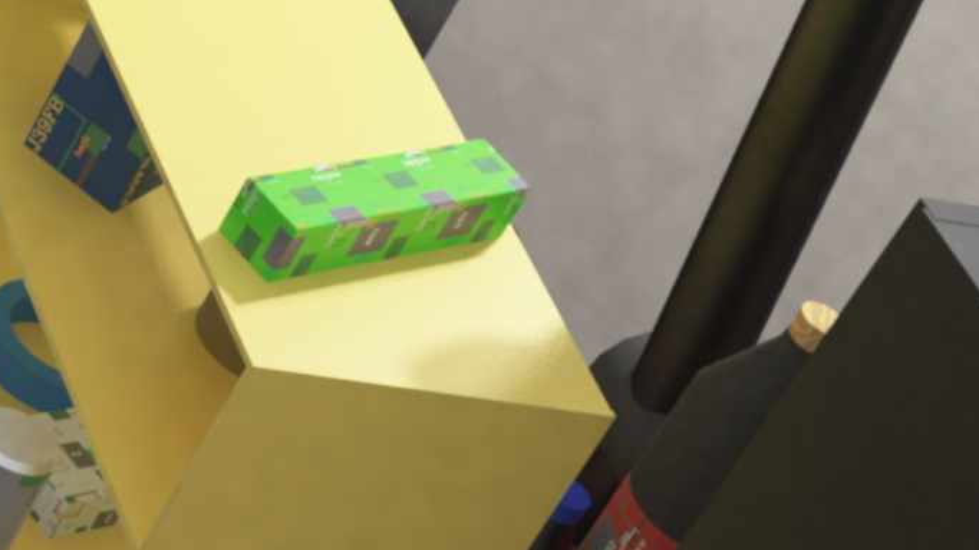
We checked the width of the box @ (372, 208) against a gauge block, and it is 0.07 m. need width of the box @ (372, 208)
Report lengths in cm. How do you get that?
True size ≈ 7.0 cm (given)
Answer: 7.0 cm
